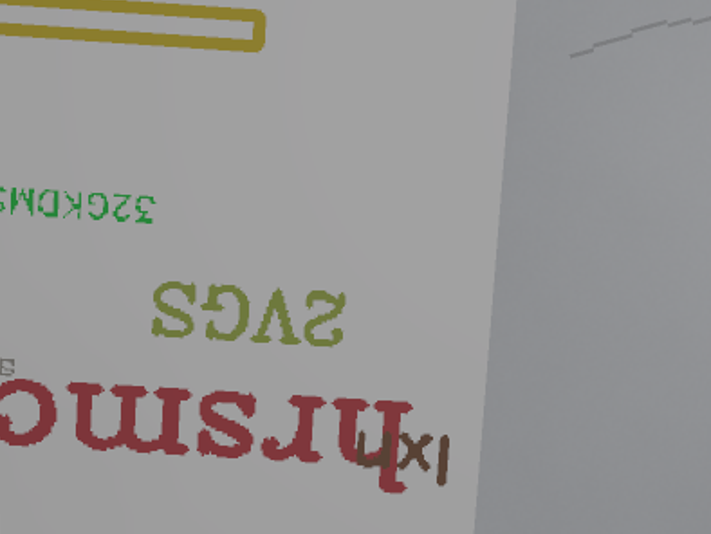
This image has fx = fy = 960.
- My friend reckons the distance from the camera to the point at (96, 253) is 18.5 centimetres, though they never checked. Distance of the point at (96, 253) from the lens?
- Somewhere near 14.8 centimetres.
